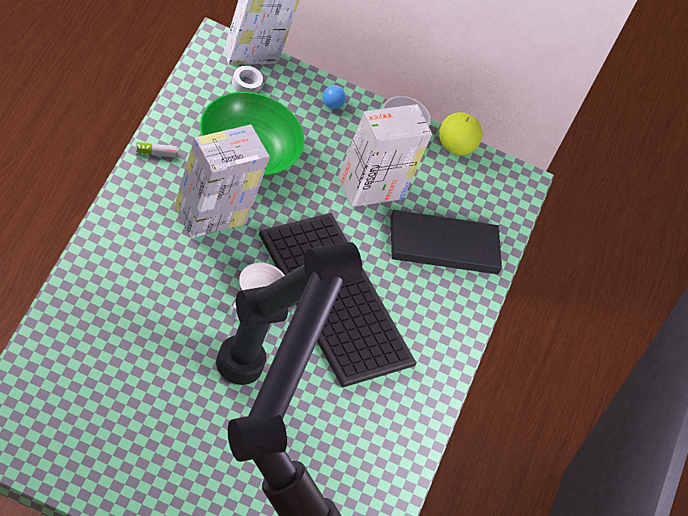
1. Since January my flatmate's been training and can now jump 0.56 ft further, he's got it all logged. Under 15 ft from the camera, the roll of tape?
yes
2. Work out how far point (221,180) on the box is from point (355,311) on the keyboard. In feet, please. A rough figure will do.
My estimate is 1 ft.
